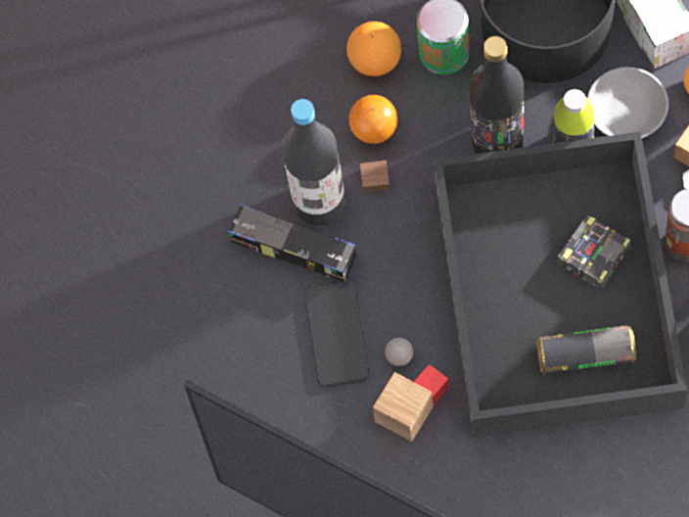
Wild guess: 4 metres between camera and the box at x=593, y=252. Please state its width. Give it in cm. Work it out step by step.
Distance from the camera ≈ 375.6 cm
Endpoints: (571, 237), (615, 266)
Size in pixels = √((615 - 571)² + (266 - 237)²) = 53 px
Focal length ≈ 2630 px
True size = distance from the camera · size in pixels / focal length = 375.6 · 53 / 2630 = 7.6 cm
